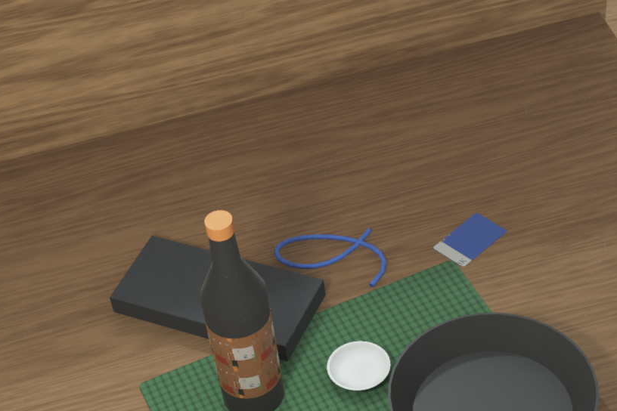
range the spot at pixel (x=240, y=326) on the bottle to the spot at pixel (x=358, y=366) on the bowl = 0.22 m.
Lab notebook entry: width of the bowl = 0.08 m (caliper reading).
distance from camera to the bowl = 1.81 m.
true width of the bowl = 0.08 m.
